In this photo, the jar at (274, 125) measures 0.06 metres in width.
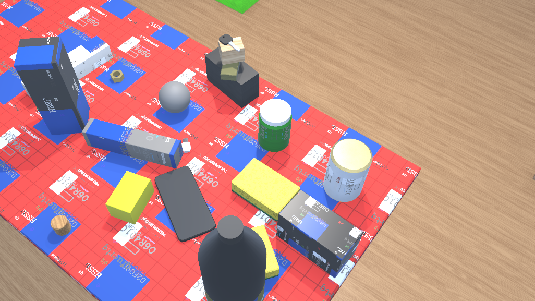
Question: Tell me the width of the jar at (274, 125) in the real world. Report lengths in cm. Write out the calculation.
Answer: Physical size ≈ 6.0 cm (your figure)
No estimate is needed, so the answer is 6.0 cm.
